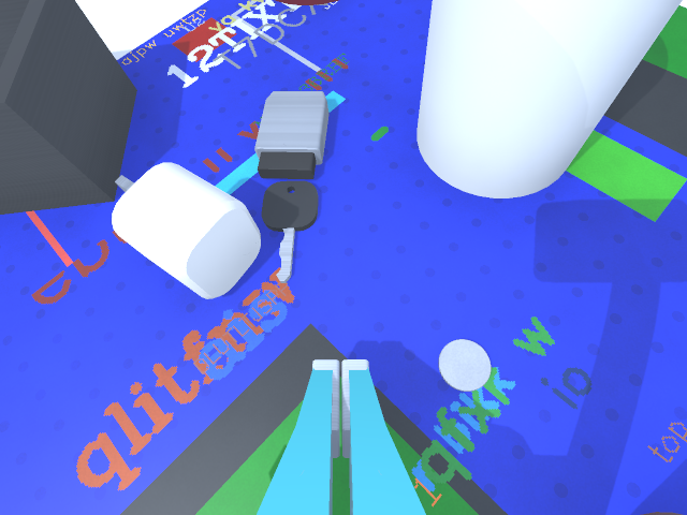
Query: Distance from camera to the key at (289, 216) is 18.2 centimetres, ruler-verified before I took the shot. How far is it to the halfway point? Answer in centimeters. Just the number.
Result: 9.1
